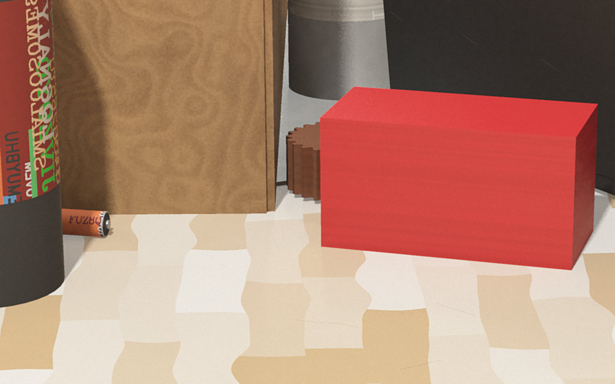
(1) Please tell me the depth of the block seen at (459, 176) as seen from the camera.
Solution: 82 cm.
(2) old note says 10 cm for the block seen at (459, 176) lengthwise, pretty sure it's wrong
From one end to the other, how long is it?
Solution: 11 cm.
